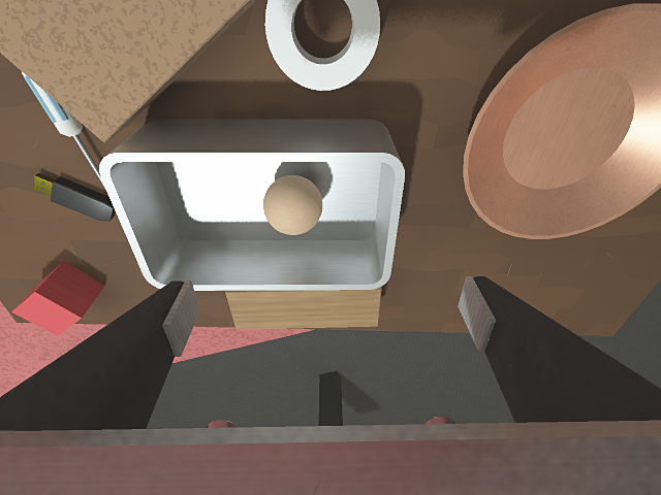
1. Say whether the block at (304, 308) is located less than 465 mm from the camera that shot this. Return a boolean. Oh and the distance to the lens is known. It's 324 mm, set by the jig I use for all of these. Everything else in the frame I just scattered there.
true
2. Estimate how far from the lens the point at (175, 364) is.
roughly 1965 mm
